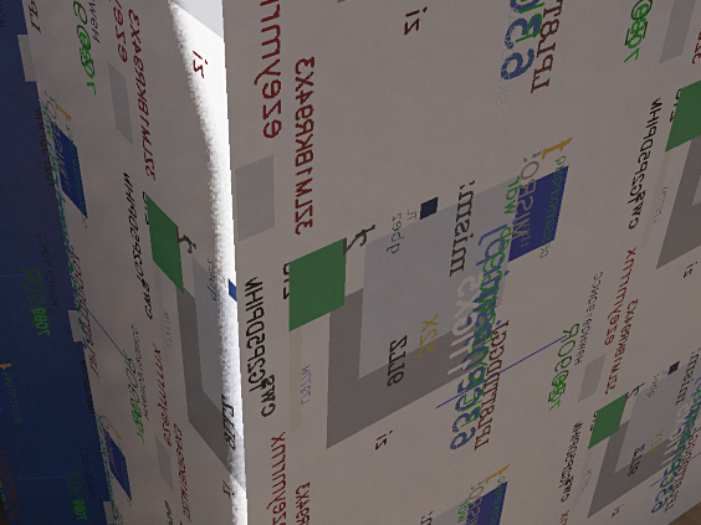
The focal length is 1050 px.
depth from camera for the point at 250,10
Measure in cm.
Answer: 10.8
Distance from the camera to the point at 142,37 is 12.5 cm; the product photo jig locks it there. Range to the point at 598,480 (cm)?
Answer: 23.8
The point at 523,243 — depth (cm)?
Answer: 16.6
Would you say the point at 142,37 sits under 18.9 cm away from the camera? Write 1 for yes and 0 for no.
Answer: 1
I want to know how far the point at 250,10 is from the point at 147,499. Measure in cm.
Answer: 12.7
